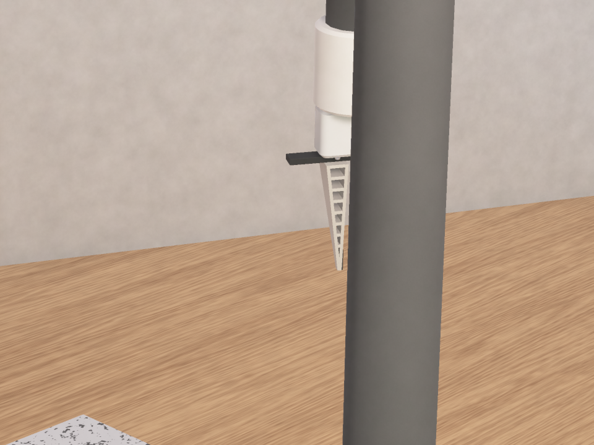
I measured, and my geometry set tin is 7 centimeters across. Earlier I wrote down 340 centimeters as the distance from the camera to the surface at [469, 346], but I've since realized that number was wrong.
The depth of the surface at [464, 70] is 424 centimeters.
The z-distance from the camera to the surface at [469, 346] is 345 centimeters.
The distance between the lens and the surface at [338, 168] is 142 centimeters.
